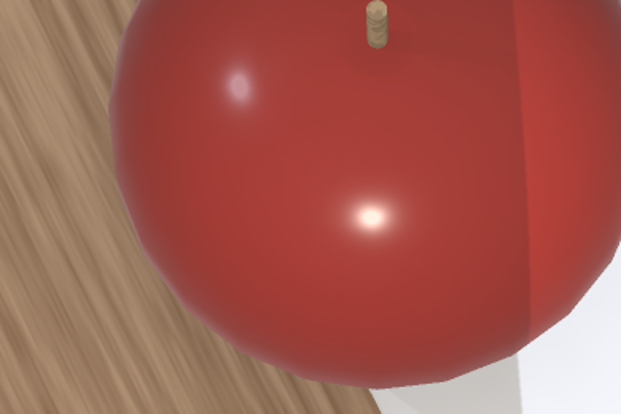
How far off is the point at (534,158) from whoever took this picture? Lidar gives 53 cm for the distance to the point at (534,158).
53 cm.
